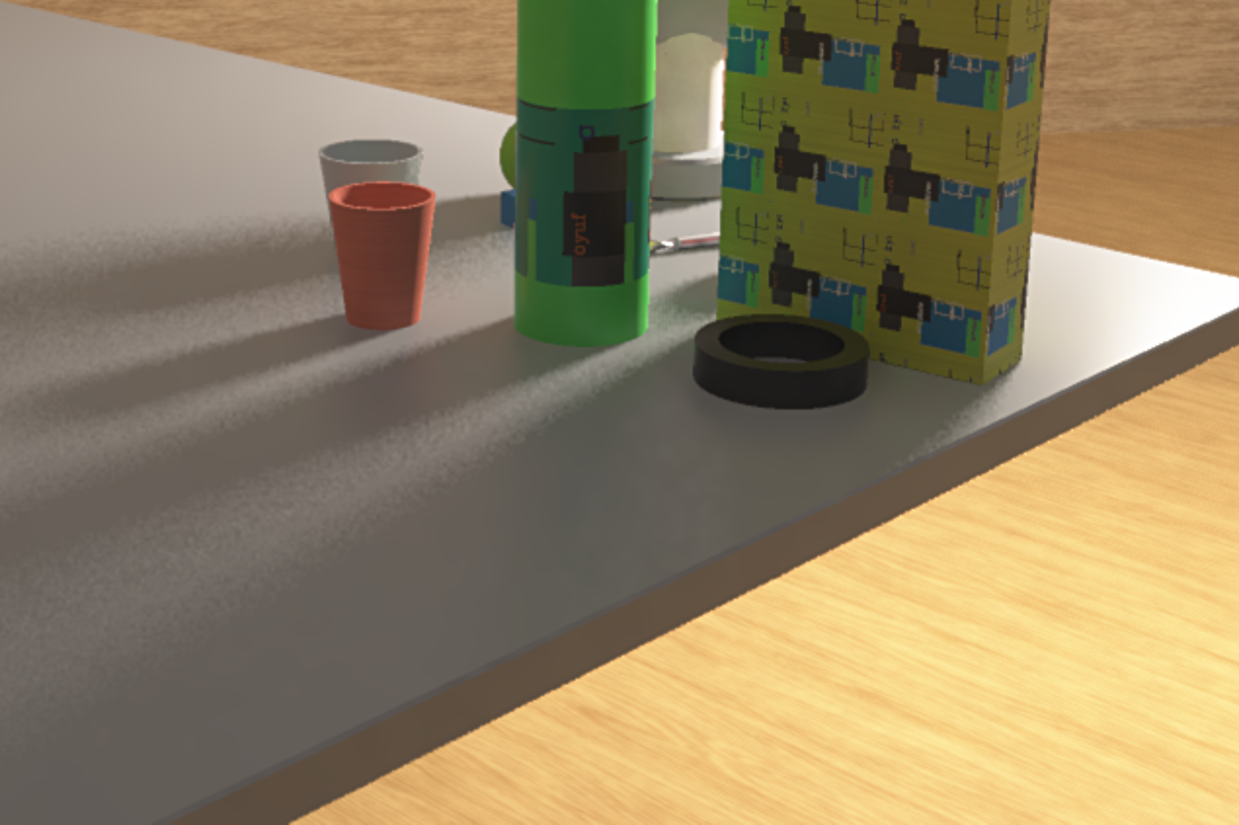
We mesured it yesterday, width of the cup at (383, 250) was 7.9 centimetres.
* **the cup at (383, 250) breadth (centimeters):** 7.9
